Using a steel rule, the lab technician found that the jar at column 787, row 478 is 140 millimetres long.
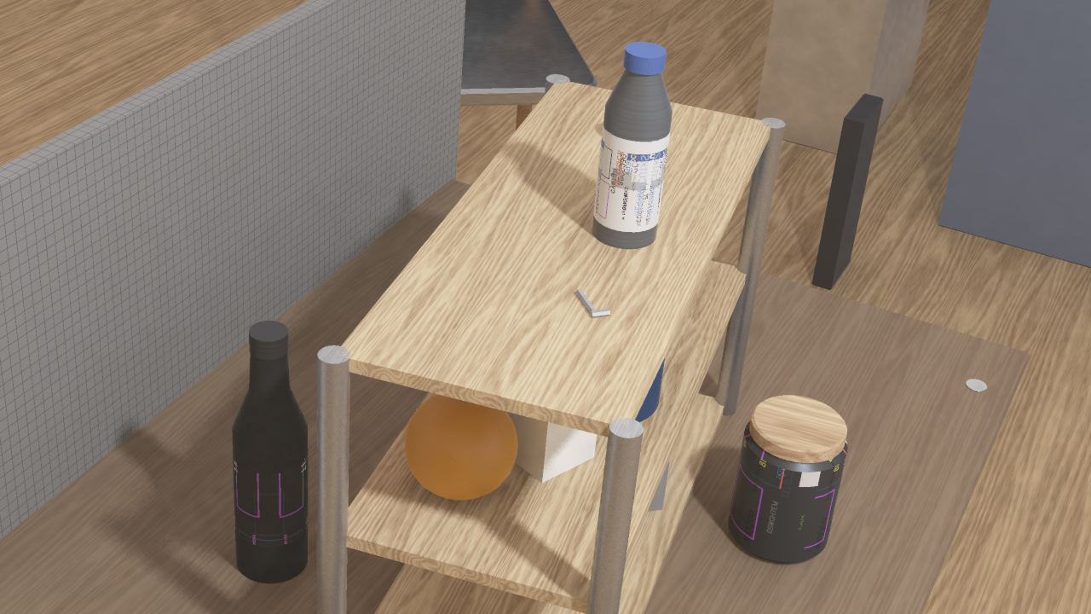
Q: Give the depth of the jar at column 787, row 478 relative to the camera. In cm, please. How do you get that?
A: Physical span = 14.0 cm (from the question)
Endpoints: (772, 560), (804, 396)
Span in the image = √((804 − 772)² + (560 − 396)²) = 167 px
Focal length ≈ 1600 px
Distance = focal length × physical span ÷ span in the image = 1600 × 14.0 ÷ 167 = 134.1 cm
